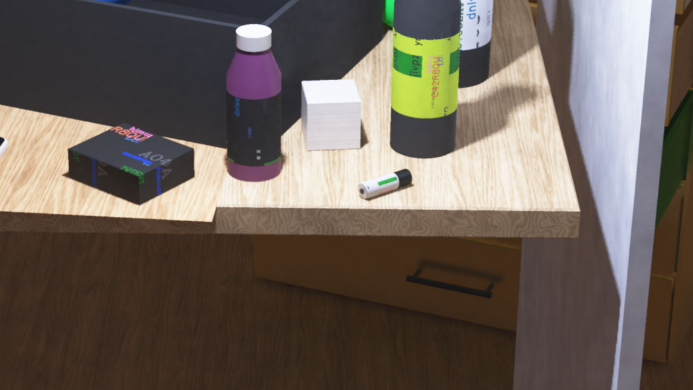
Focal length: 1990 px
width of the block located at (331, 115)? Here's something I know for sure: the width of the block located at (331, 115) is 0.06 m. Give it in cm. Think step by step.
Real size: about 6.0 cm (as stated)
There's nothing to calculate: the width is 6.0 cm.
